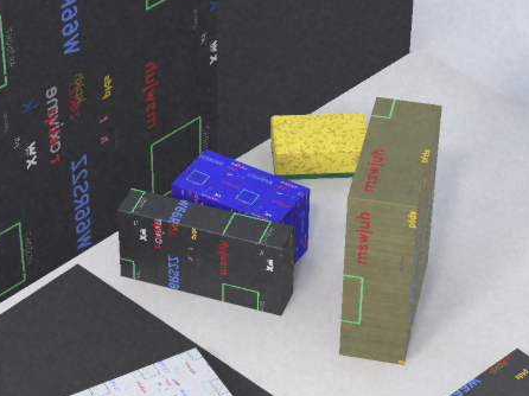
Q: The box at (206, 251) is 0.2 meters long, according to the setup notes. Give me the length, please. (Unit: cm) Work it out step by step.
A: True size ≈ 20.0 cm (your figure)
There's nothing to calculate: the length is 20.0 cm.
